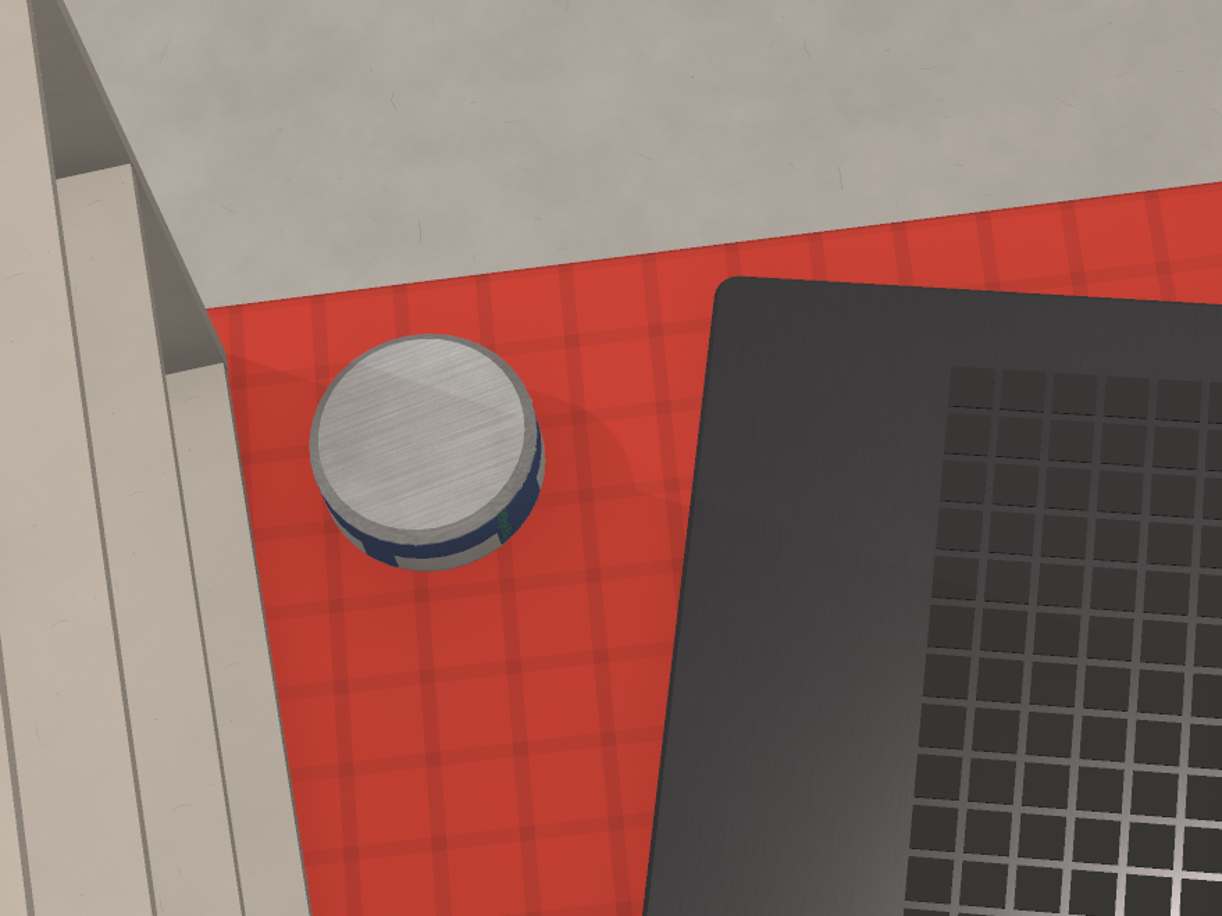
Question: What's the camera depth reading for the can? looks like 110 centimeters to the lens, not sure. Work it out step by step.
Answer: Physical span ≈ 8.3 cm
Edge pixels: (325, 498), (532, 406)
Apparent span = √((532 − 325)² + (498 − 406)²) = 227 px
Focal length ≈ 3850 px
Depth = focal length × physical span / apparent span = 3850 × 8.3 / 227 = 140.8 cm
